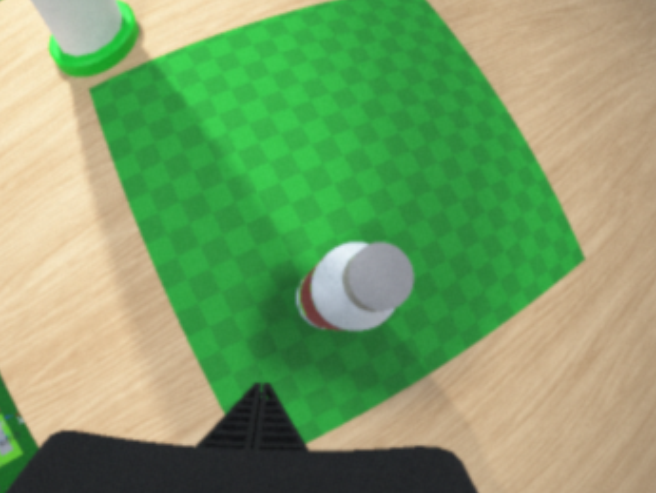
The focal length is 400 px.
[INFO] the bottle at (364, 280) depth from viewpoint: 17.3 centimetres
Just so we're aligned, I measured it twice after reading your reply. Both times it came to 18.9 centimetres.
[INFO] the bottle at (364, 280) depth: 18.9 centimetres
